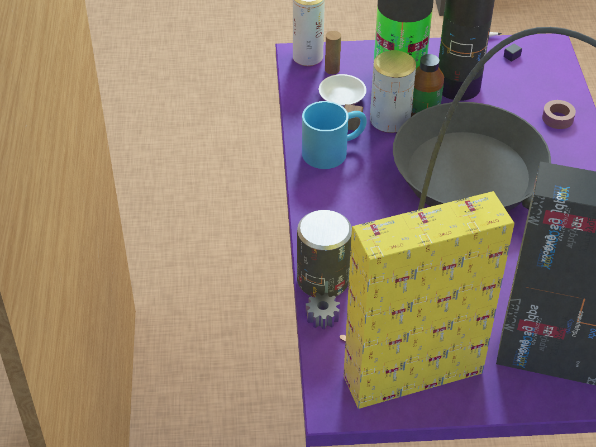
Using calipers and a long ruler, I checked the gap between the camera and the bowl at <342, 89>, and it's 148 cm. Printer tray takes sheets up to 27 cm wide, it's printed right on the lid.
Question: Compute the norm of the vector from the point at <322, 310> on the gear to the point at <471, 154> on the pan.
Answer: 33 cm

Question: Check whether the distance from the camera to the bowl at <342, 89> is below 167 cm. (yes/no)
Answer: yes

